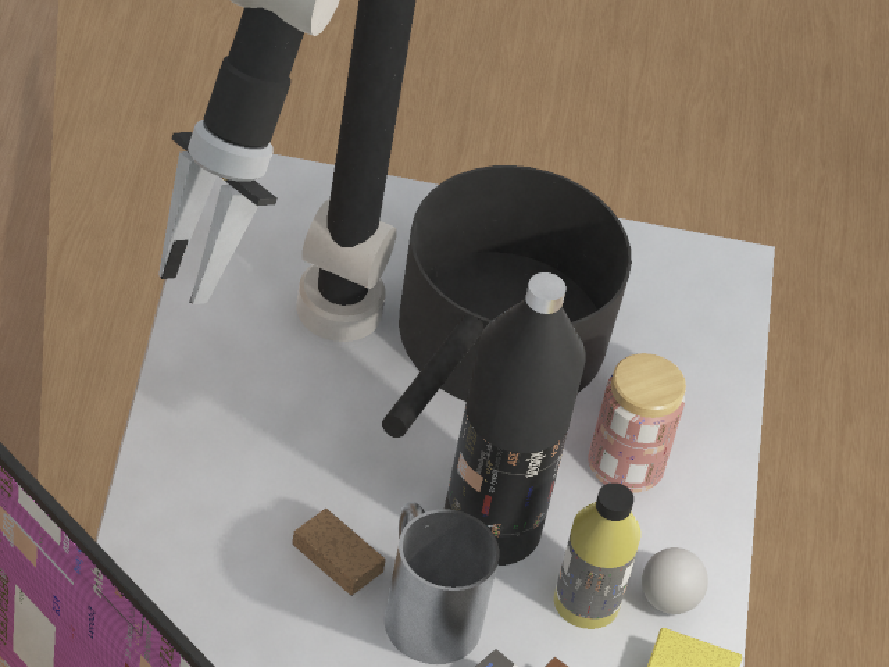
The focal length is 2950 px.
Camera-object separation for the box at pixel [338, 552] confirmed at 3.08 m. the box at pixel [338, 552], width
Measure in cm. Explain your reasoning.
Depth = 308.0 cm (given)
Edges: (322, 570), (355, 532)
Span in pixels = sqrt((355 - 322)^2 + (570 - 532)^2) = 50 px
Real span = depth * span in pixels / focal length = 308.0 * 50 / 2950 = 5.2 cm
